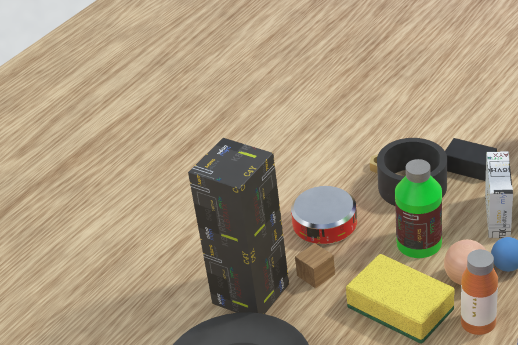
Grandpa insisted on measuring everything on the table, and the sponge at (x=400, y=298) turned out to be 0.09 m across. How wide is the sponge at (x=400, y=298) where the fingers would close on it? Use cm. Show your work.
Physical size = 9.0 cm (from the question)
There's nothing to calculate: the width is 9.0 cm.
